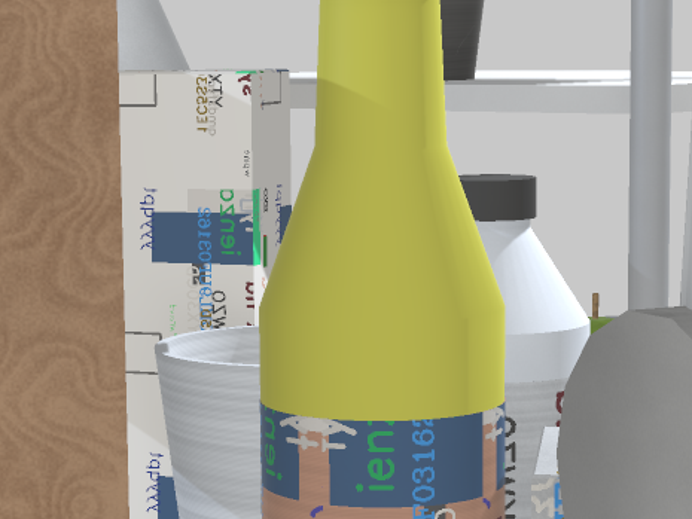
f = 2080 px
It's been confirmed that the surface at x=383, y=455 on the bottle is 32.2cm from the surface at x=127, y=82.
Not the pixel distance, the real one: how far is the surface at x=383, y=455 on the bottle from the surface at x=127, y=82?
32.2cm.
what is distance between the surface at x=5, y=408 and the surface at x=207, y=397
Around 23.4cm.
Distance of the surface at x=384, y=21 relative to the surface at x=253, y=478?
Around 22.8cm.
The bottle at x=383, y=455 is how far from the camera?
Around 63.9cm.
